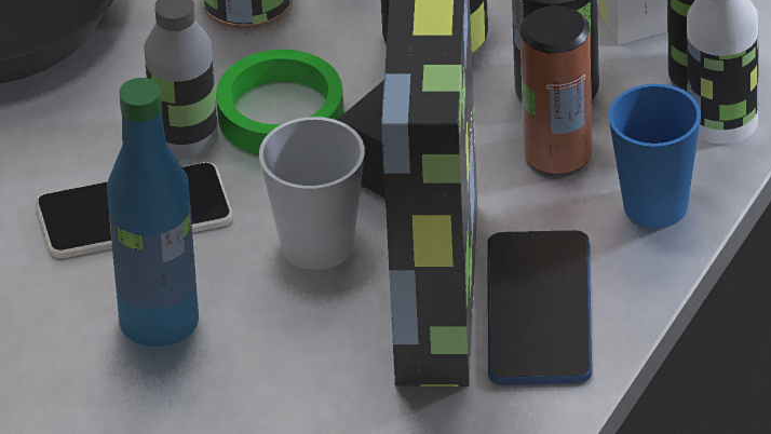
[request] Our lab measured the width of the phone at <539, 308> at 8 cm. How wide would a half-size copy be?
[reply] 4 cm.
